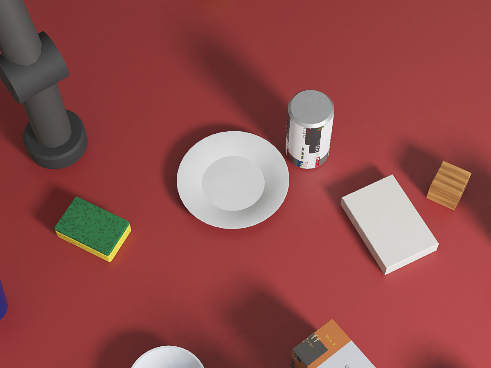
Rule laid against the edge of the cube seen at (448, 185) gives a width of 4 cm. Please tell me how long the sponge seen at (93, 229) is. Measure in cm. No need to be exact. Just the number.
8

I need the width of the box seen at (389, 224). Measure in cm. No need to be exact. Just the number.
8

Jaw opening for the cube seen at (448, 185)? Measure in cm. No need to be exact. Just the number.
4

